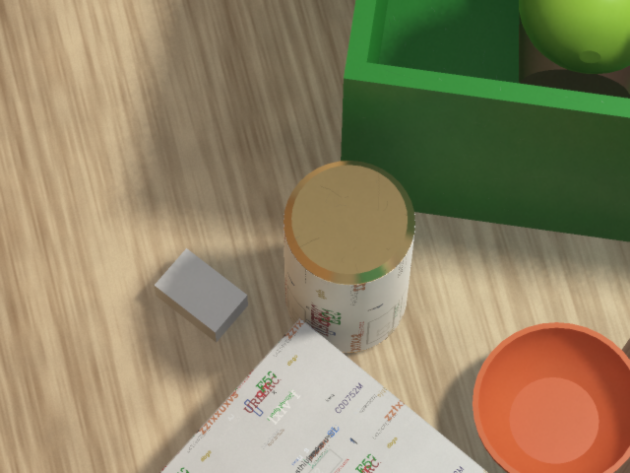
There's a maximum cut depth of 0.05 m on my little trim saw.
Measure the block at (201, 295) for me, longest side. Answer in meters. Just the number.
0.05
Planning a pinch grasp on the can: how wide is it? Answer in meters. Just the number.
0.06
